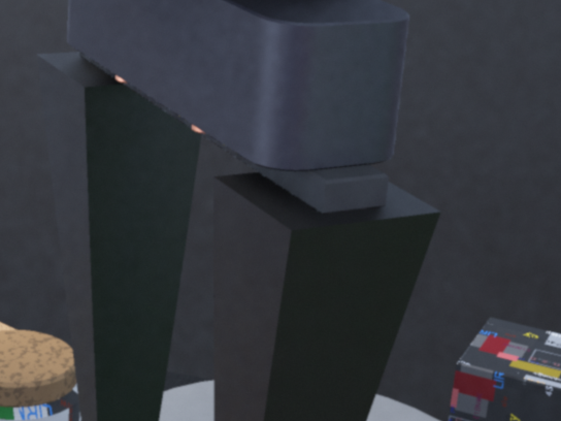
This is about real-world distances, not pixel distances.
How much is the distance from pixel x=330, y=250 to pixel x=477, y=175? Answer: 102.3 cm.
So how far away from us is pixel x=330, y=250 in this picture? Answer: 24.8 cm.
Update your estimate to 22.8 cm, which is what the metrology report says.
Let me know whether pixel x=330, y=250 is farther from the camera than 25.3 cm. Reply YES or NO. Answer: NO.
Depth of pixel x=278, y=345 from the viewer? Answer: 23.4 cm.
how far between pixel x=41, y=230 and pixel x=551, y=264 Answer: 41.5 cm.
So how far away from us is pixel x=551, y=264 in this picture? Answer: 116.7 cm.
